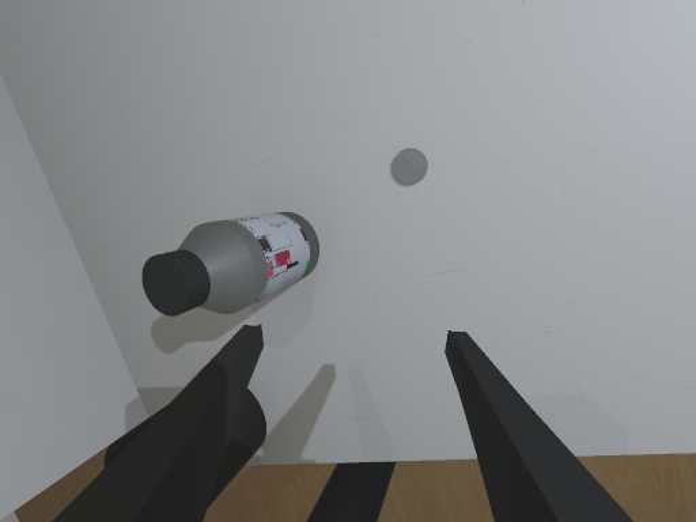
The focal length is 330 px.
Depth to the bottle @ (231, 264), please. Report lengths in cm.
Looks like 16.8 centimeters.
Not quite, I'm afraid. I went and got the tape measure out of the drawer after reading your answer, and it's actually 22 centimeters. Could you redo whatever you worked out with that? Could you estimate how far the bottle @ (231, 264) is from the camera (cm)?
It's 22 centimeters away.
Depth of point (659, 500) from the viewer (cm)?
134.4 centimeters.
